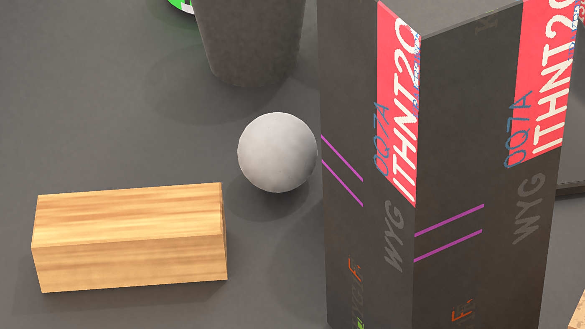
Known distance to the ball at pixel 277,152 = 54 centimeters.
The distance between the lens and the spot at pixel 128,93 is 62.4 centimeters.
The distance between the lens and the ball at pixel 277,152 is 54 centimeters.
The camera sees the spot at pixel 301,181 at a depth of 55.1 centimeters.
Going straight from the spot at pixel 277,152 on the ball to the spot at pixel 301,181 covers 2 centimeters.
